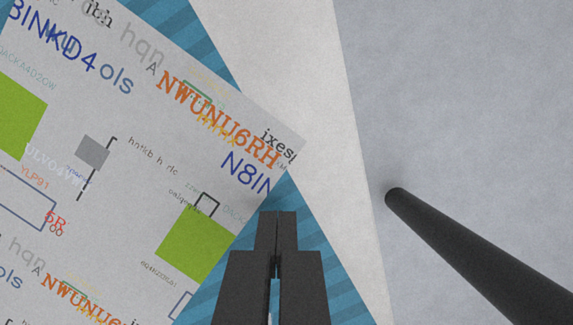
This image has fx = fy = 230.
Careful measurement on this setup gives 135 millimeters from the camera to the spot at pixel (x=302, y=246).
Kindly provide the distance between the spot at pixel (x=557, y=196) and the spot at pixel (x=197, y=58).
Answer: Straight line: 1000 millimeters.
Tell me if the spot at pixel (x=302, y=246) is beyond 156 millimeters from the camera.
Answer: no
